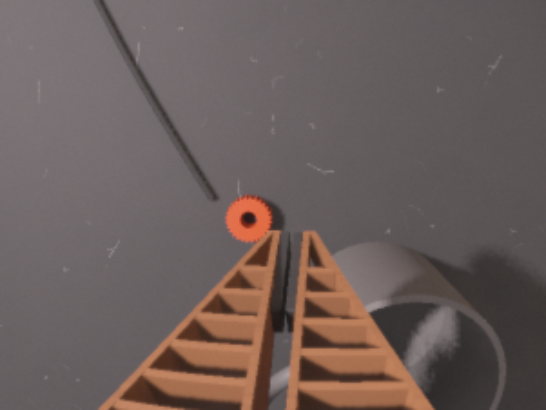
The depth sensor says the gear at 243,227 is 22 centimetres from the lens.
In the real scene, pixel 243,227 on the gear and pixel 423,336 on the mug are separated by 10.5 centimetres, point to point.
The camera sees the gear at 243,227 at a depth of 22 centimetres.
